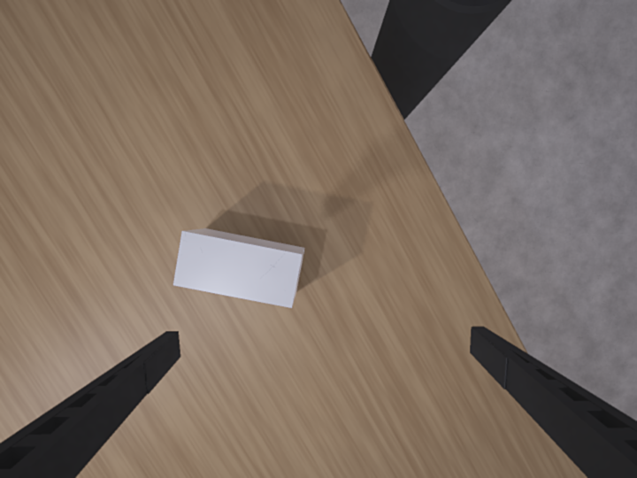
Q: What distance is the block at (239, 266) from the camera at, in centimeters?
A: approximately 20.7 centimetres
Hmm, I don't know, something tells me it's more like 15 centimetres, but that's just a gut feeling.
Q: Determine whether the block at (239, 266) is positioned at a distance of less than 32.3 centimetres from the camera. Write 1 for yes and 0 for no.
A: 1
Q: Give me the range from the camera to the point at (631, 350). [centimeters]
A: approximately 96.5 centimetres
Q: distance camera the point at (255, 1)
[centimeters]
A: approximately 23.4 centimetres
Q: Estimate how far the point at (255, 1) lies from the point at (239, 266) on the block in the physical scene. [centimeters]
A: approximately 20.2 centimetres
